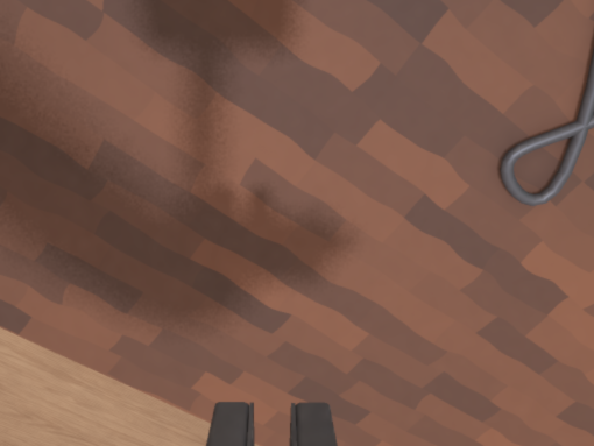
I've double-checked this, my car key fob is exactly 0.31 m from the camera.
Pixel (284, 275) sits 0.277 m from the camera.
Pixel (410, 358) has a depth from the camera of 0.311 m.
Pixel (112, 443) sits 1.545 m from the camera.
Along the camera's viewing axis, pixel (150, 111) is 0.229 m out.
